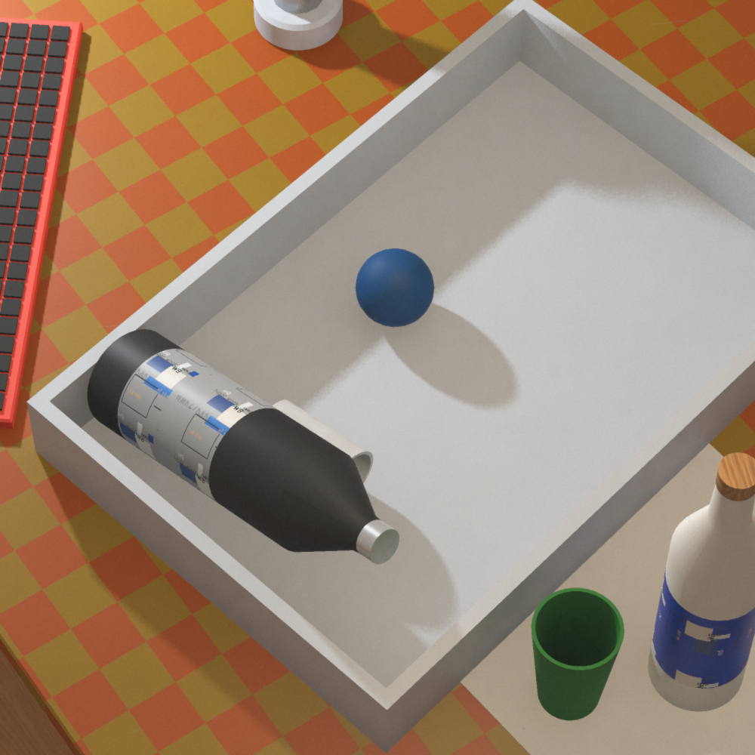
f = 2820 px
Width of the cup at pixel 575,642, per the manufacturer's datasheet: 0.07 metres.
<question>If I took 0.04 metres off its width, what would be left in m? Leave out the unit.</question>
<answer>0.03</answer>
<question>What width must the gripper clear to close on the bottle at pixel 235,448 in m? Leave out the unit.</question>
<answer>0.1</answer>
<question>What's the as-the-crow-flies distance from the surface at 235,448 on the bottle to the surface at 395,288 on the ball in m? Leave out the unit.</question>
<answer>0.28</answer>
